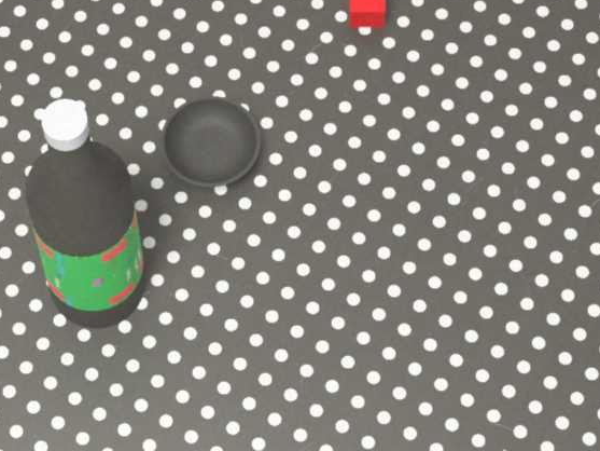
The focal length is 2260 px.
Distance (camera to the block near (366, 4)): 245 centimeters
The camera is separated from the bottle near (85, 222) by 211 centimeters.
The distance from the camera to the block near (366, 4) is 245 centimeters.
